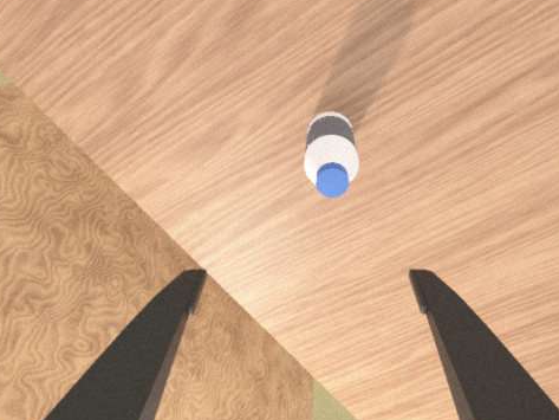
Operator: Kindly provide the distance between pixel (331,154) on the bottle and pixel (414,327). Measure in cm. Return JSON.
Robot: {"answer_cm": 39.4}
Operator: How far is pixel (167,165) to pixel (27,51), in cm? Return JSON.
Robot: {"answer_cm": 18.8}
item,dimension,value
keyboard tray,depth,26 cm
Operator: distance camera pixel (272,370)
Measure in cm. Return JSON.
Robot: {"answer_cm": 99.6}
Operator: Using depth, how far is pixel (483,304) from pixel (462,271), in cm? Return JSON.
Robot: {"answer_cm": 8.1}
